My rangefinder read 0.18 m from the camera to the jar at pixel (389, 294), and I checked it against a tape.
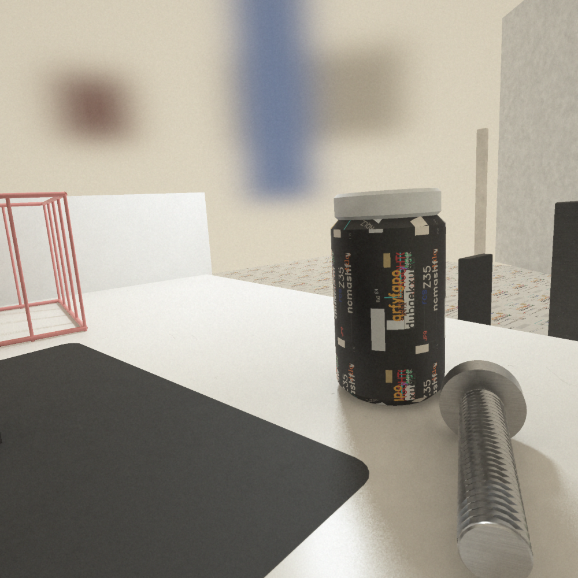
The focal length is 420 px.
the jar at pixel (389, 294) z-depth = 0.18 m
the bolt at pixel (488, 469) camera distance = 0.109 m
